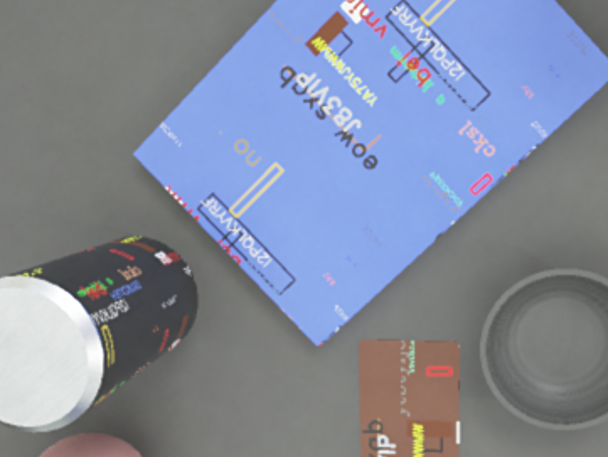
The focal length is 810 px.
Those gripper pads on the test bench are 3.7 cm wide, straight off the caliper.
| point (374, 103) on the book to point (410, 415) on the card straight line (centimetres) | 16.6 |
